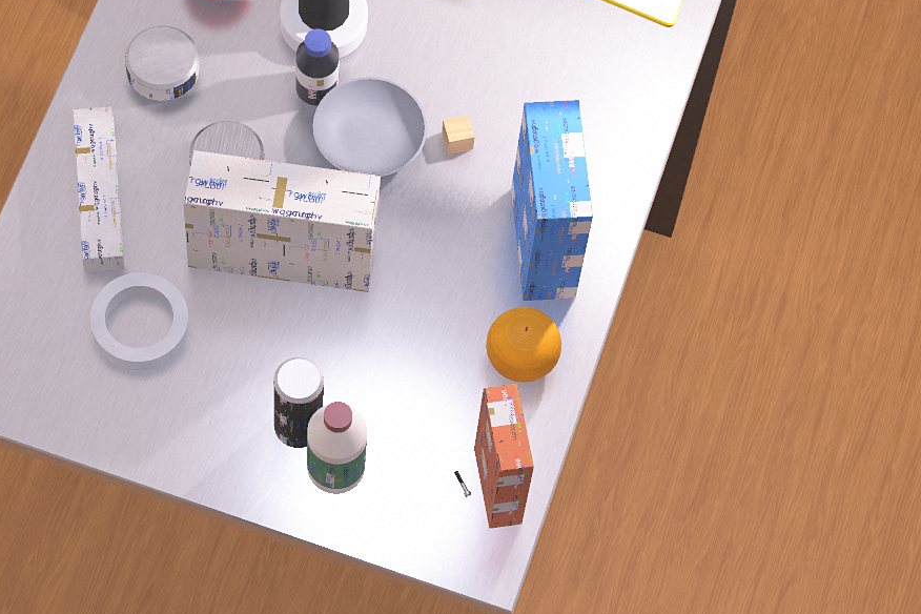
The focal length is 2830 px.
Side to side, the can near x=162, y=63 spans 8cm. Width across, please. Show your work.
Actual size ~ 8.0 cm (given)
There's nothing to calculate: the width is 8.0 cm.
